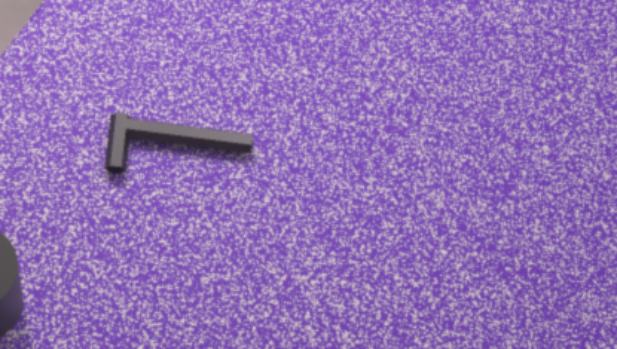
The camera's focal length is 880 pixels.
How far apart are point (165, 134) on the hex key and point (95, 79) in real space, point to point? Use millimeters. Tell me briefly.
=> Somewhere around 45 mm.
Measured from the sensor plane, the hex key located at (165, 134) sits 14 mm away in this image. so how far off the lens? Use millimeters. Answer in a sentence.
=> That 14 mm doesn't fit this picture. I'd estimate 392 mm.
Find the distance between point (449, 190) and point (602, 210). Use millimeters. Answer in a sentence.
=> It comes to 77 mm.
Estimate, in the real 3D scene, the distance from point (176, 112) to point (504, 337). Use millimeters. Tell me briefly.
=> roughly 181 mm
